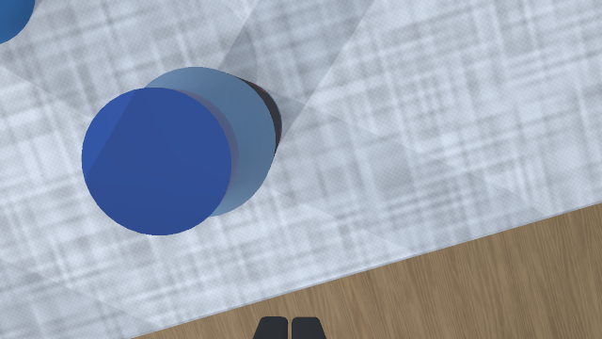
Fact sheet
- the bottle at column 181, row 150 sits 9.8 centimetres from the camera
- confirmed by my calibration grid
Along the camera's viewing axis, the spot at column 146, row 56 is 23.1 centimetres out.
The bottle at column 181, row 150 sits 9.8 centimetres from the camera.
